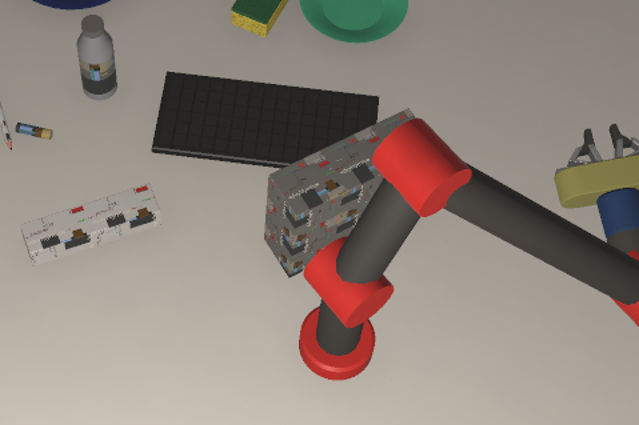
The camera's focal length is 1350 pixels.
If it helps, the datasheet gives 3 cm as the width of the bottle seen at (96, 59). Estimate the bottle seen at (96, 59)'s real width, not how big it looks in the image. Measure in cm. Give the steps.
Real size = 3.0 cm, as given
No estimate is needed, so the answer is 3.0 cm.
